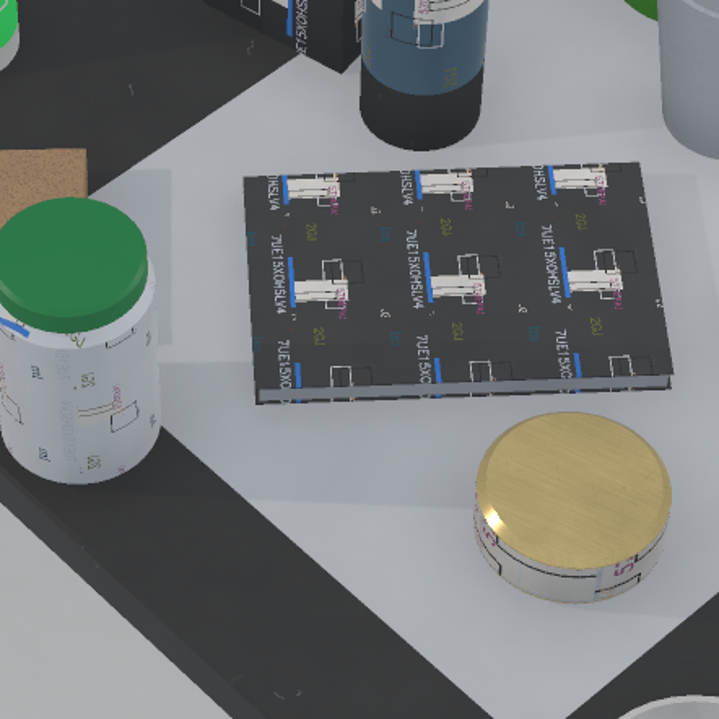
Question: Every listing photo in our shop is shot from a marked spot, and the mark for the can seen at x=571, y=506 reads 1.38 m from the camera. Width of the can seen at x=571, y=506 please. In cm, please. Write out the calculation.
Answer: Distance: about 138.0 cm (from the question)
Endpoints: (474, 507), (669, 507)
Apparent size = 669 - 474 = 195 px
Focal length: about 3190 px
Physical size = distance * apparent size / focal length = 138.0 * 195 / 3190 = 8.4 cm
